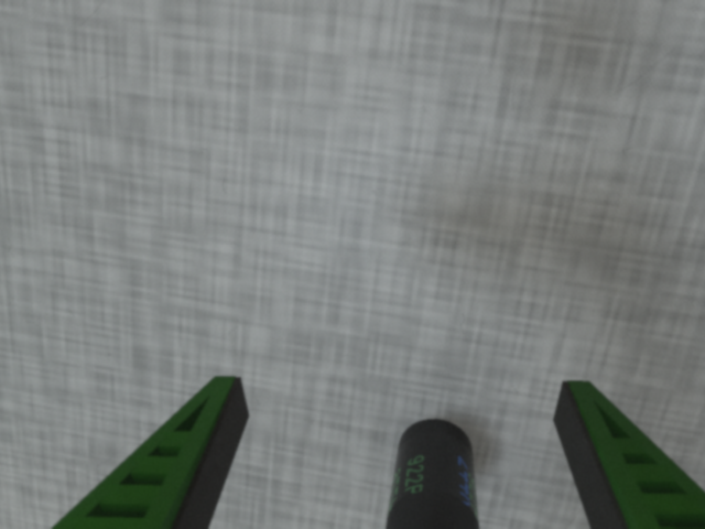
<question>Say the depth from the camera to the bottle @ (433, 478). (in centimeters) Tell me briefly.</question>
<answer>Depth: 26.2cm.</answer>
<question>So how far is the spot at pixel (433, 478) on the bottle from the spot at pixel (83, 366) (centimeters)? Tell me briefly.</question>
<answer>Straight line: 26.5cm.</answer>
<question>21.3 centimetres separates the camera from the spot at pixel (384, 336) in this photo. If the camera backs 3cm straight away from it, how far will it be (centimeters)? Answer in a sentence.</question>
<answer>It works out to 24.3cm.</answer>
